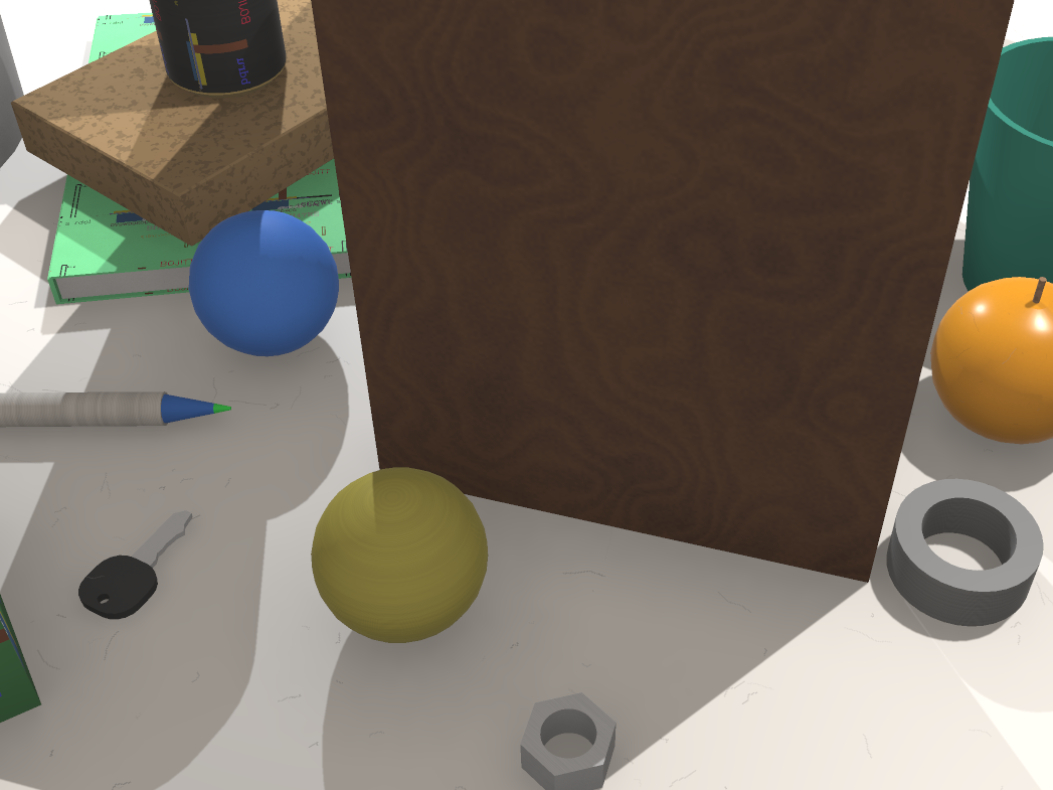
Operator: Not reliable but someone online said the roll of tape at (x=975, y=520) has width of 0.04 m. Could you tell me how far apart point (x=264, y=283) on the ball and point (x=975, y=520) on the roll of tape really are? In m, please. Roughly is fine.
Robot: 0.27 m
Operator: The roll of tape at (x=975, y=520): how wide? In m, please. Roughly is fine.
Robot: 0.05 m
